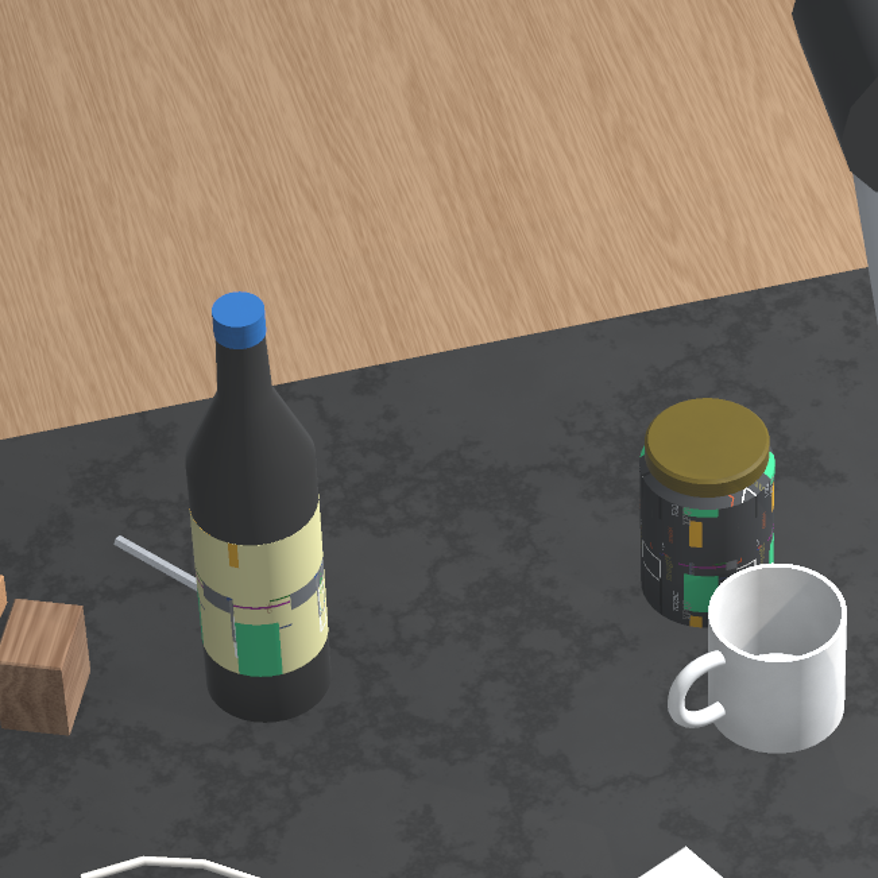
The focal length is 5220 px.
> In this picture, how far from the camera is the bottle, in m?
3.03 meters
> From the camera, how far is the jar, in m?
3.12 meters
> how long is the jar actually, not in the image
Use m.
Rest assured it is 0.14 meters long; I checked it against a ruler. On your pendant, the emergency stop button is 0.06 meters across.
0.14 meters
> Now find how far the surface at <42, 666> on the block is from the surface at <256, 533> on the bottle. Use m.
0.17 meters
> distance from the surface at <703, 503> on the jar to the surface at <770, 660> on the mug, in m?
0.11 meters
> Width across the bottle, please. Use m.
0.07 meters
